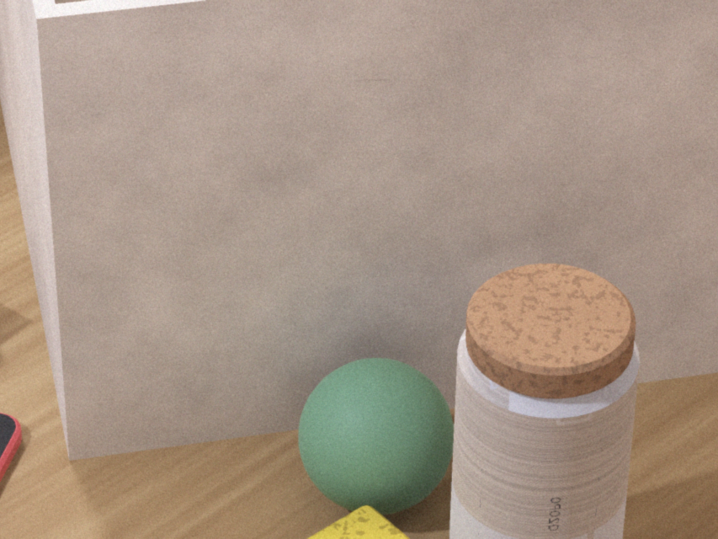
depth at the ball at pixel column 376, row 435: 112.2 cm
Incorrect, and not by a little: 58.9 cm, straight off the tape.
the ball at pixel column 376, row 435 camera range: 58.9 cm
